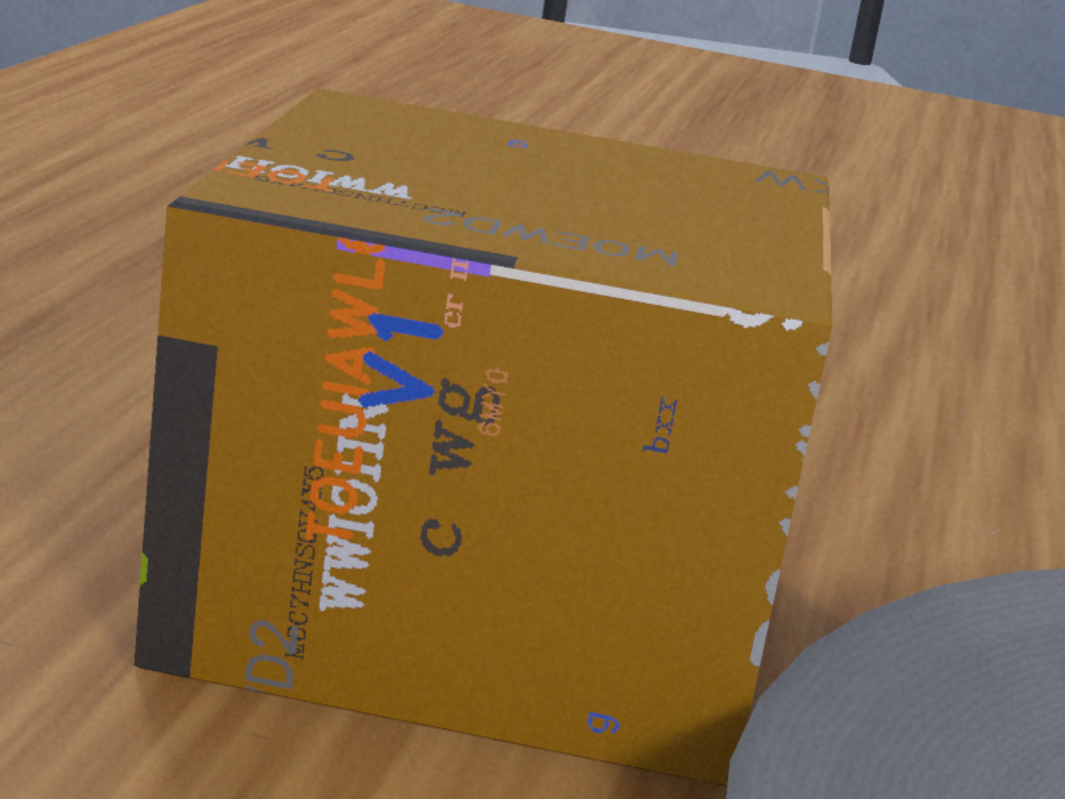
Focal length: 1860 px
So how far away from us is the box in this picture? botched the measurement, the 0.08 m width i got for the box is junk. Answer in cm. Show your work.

True span ≈ 10.6 cm
Endpoints: (155, 357), (798, 486)
Span in pixels = √((798 − 155)² + (486 − 357)²) = 656 px
Distance = focal length × true span ÷ span in pixels = 1860 × 10.6 ÷ 656 = 30.1 cm
